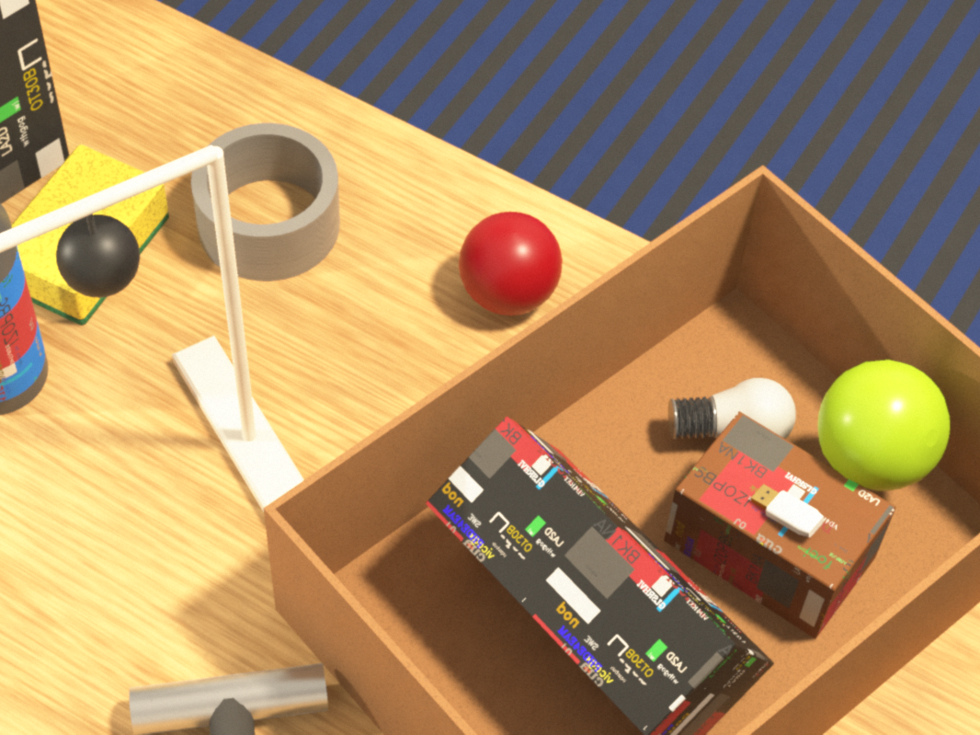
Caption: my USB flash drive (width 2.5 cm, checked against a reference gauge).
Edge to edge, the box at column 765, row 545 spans 11.4 cm.
